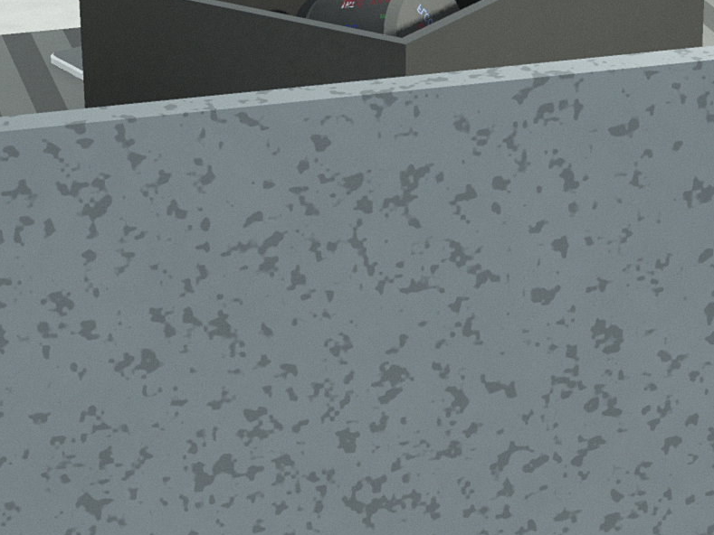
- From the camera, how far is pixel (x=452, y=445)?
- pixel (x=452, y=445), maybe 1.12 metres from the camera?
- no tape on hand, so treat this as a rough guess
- 1.41 metres
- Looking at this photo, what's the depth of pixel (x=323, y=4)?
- 1.95 metres
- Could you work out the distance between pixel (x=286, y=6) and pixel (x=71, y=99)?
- 0.31 metres
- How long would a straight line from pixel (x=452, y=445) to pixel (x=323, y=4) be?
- 0.6 metres
